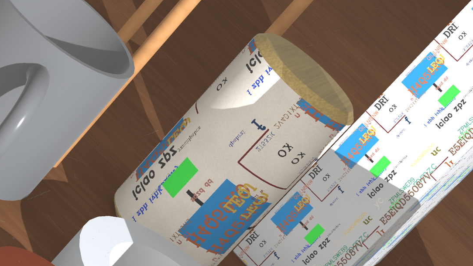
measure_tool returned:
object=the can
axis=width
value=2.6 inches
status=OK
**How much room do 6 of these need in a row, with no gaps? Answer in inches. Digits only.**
15.6

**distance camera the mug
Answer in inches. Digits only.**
21.9

